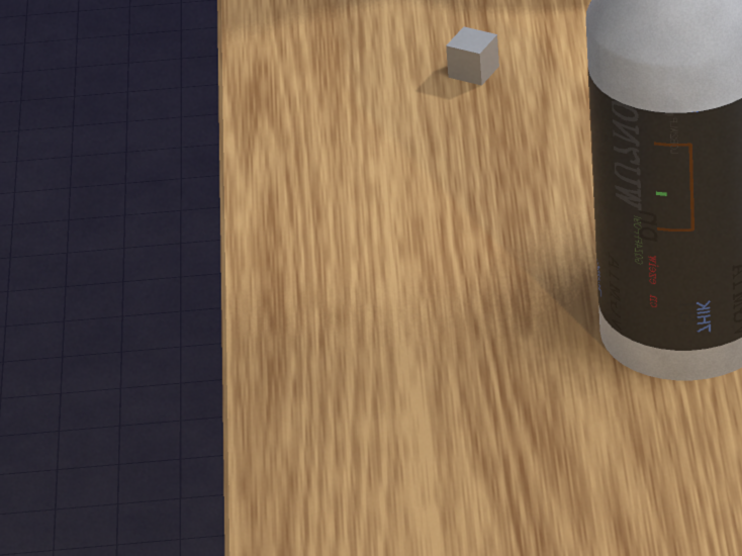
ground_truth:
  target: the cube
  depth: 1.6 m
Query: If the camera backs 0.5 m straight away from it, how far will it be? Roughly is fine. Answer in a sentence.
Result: It works out to 2.1 m.
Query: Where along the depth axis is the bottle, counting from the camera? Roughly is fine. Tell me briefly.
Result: 1.4 m.
